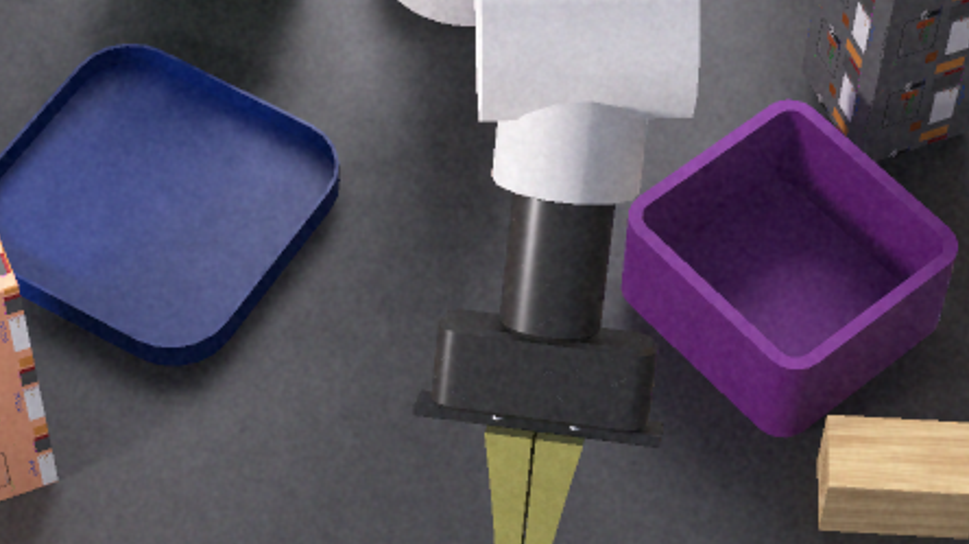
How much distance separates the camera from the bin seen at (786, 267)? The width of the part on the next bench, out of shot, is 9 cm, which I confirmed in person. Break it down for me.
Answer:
Actual size ≈ 14.9 cm
Endpoints: (687, 163), (888, 364)
Size in pixels = sqrt((888 - 687)^2 + (364 - 163)^2) = 284 px
Focal length ≈ 2860 px
Distance from the camera = focal length * actual size / size in pixels = 2860 * 14.9 / 284 = 150.0 cm
